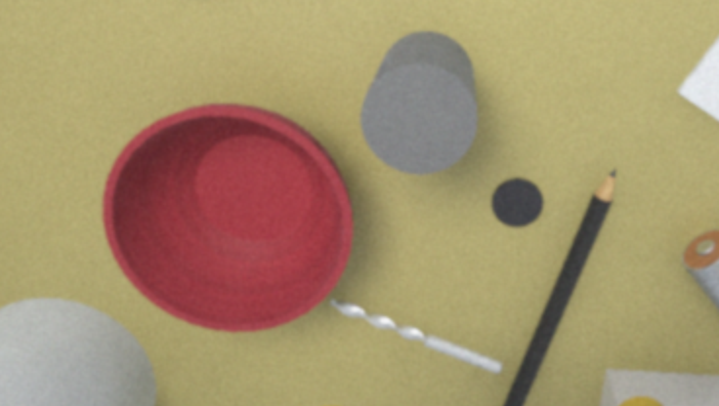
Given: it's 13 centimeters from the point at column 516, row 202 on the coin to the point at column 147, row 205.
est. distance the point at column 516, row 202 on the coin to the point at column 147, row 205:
13 centimeters
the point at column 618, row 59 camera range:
23.5 centimeters
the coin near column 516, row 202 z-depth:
26 centimeters
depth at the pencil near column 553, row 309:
27 centimeters
